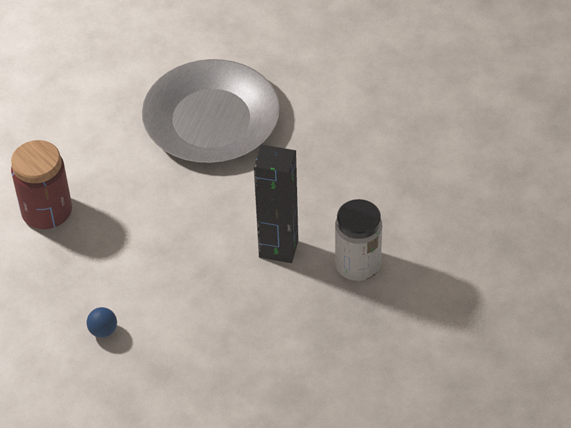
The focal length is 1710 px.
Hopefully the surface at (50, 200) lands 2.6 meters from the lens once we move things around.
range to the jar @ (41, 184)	2.23 meters
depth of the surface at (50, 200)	2.26 meters
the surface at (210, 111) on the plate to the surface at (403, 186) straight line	0.3 meters
